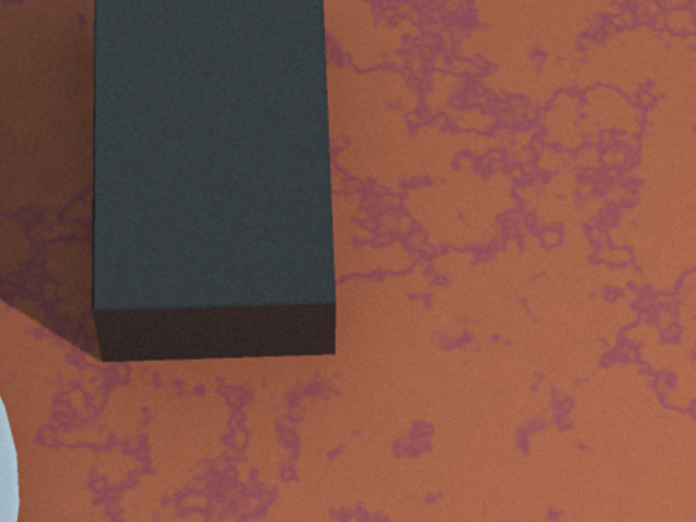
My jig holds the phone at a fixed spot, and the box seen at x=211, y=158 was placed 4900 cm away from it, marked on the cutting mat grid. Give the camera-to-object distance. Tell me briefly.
It looks closer to 85.5 cm, so I'd double-check that 4900 cm.
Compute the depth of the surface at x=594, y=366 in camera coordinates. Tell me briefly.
Roughly 87.1 cm.
